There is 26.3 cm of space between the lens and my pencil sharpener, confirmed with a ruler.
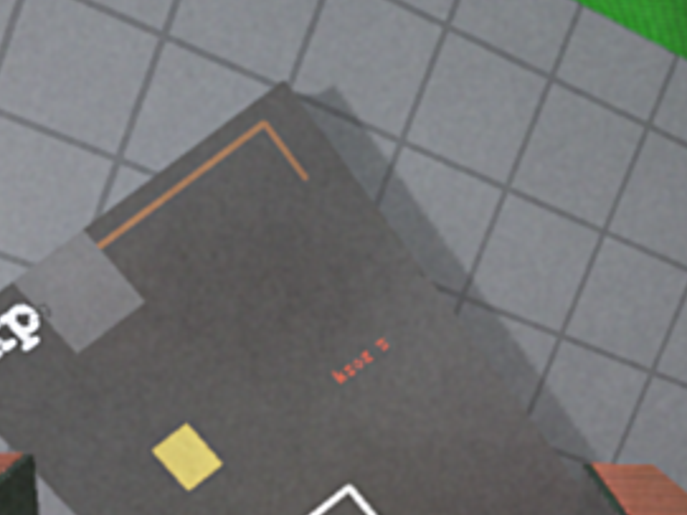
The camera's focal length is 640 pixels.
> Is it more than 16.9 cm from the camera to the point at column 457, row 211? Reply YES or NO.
YES
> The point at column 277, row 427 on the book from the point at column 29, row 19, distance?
Approx. 14.7 cm
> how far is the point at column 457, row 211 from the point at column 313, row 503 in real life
Approx. 11.2 cm
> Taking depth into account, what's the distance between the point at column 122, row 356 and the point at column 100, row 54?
Approx. 9.3 cm
